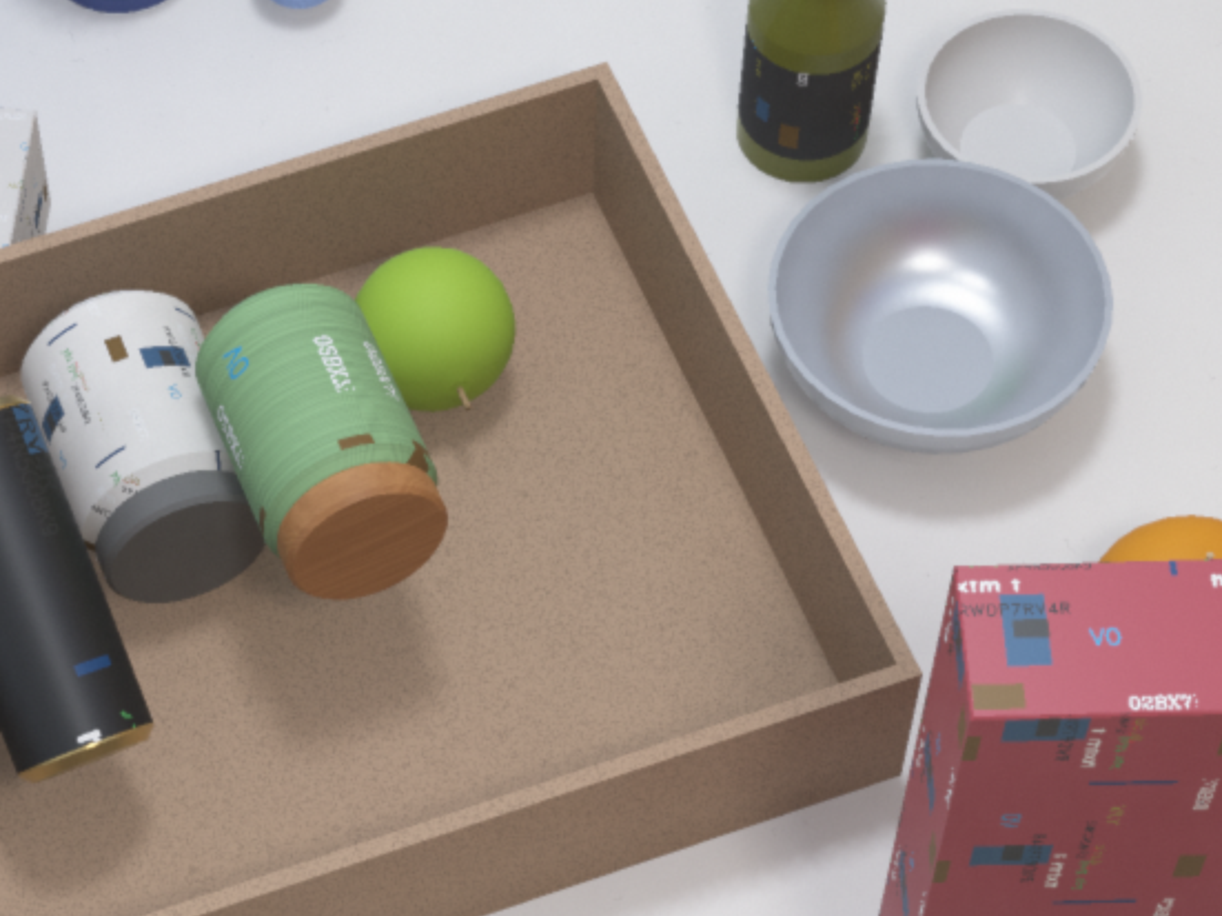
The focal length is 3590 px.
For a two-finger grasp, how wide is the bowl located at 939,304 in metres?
0.13 m.
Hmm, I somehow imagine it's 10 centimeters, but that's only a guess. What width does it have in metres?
0.13 m.
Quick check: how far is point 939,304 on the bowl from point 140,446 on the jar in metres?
0.34 m.
